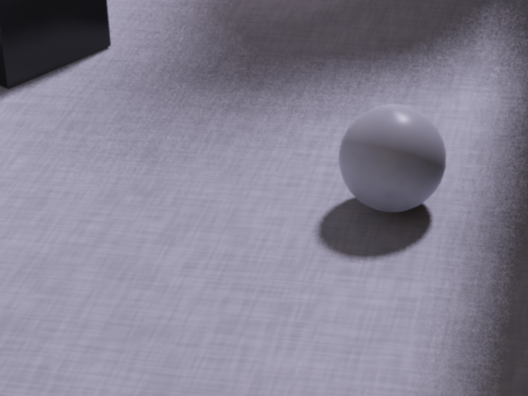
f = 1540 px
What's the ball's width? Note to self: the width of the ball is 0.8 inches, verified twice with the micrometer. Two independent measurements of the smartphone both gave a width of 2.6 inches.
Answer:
0.8 inches
